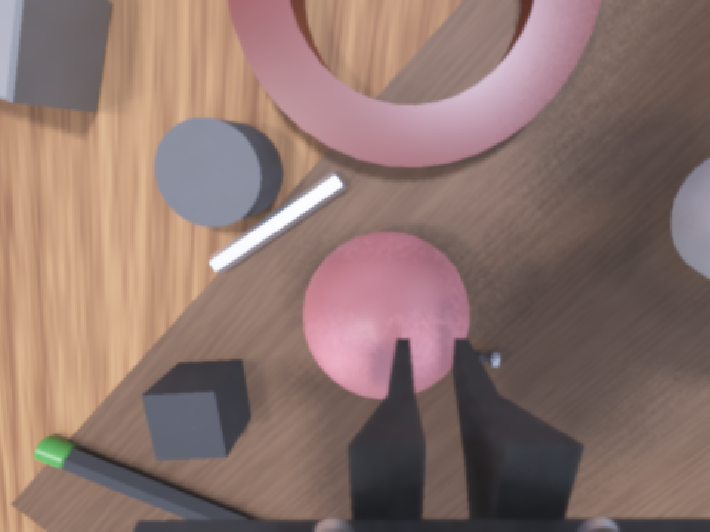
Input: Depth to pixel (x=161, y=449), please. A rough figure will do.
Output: Around 0.19 m.
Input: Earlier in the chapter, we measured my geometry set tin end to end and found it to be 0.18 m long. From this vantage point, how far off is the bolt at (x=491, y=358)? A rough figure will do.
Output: Around 0.18 m.
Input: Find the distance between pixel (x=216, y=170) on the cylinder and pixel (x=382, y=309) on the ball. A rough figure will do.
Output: Around 0.07 m.
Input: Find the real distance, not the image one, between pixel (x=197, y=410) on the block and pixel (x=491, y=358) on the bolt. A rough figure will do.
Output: Around 0.11 m.
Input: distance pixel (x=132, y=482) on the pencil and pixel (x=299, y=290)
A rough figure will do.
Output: Around 0.12 m.
